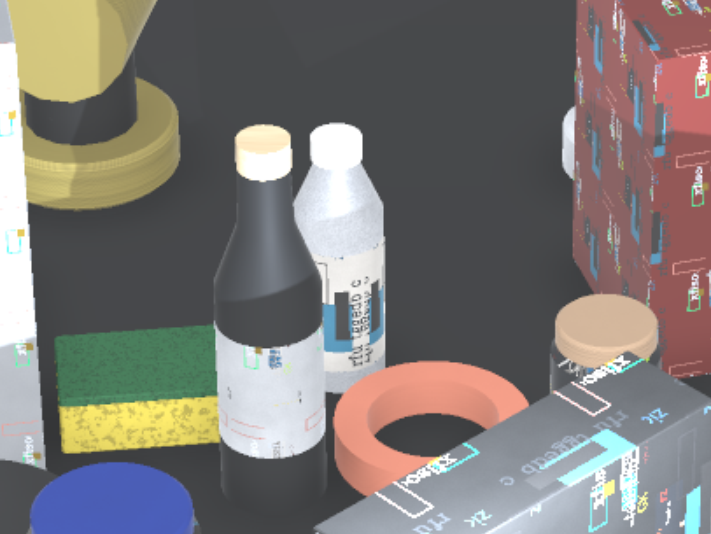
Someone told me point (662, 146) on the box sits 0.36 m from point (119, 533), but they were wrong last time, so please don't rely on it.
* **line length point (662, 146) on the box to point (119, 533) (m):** 0.44
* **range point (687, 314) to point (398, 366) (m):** 0.17
